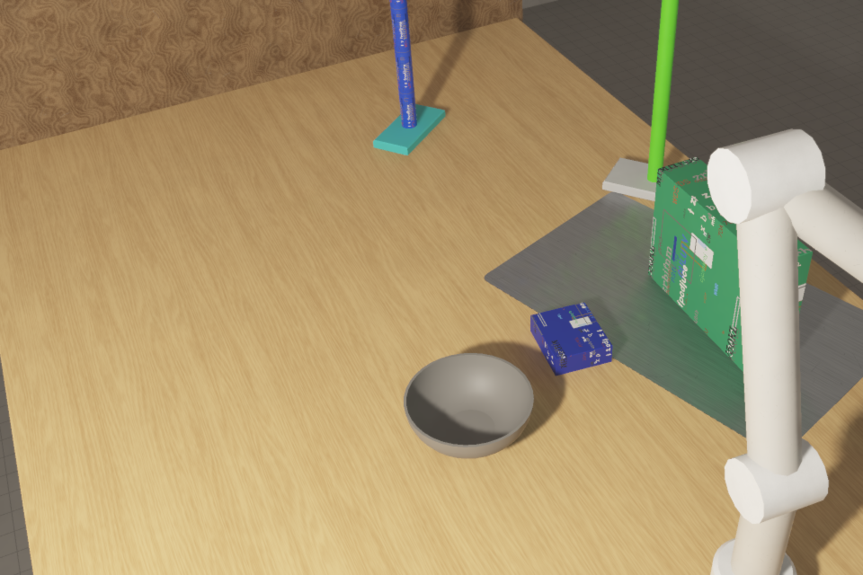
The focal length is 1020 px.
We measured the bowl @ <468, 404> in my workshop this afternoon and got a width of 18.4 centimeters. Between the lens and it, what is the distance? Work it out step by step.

True span ≈ 18.4 cm (as stated)
Edges: (404, 406), (532, 406)
Span in pixels = 532 − 404 = 128 px
Depth = focal length × true span / span in pixels = 1020 × 18.4 / 128 = 146.6 cm
